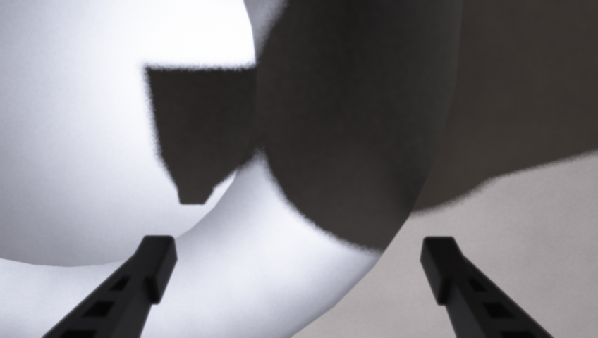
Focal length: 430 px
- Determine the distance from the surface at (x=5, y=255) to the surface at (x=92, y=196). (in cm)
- Around 4 cm
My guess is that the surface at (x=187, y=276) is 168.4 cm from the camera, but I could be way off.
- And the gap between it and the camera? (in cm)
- Around 13.9 cm
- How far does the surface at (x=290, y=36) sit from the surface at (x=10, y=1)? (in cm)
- Around 6.8 cm
